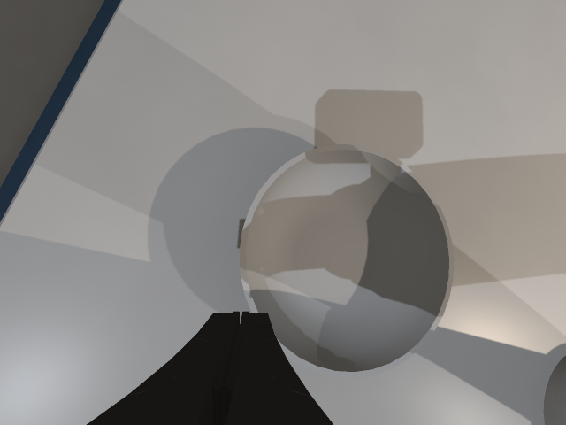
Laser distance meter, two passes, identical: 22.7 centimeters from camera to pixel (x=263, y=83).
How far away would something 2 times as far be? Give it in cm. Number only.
45.4
